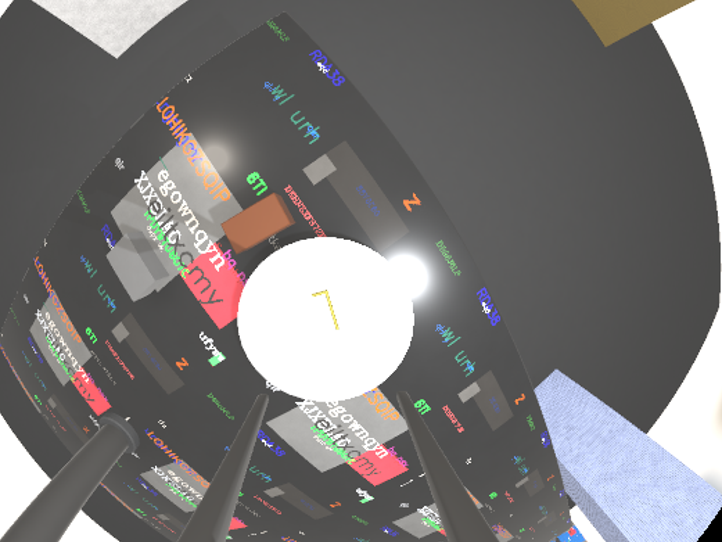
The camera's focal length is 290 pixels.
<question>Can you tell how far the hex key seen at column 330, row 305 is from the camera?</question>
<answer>346 millimeters</answer>
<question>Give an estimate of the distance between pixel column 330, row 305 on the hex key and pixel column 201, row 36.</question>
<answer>1557 millimeters</answer>
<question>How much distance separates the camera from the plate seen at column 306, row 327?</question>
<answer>352 millimeters</answer>
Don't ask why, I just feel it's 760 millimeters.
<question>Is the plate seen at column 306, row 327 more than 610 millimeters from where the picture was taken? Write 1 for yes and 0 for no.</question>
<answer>0</answer>
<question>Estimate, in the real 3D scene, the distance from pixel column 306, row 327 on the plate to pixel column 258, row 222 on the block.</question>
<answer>145 millimeters</answer>
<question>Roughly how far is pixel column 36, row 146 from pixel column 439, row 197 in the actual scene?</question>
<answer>2525 millimeters</answer>
